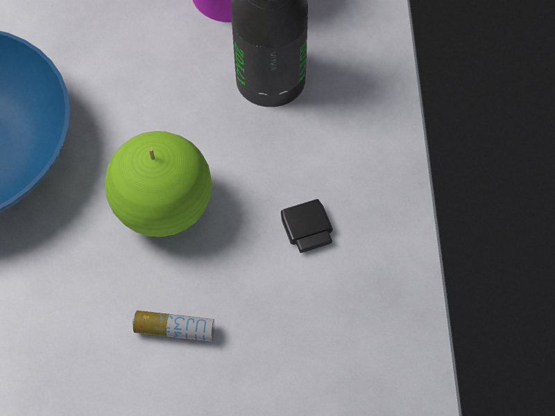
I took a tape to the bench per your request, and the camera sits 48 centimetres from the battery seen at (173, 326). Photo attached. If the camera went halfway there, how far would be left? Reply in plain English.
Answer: That comes to 24 centimetres.
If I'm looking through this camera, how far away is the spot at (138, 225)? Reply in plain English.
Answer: 48.8 centimetres from the camera.
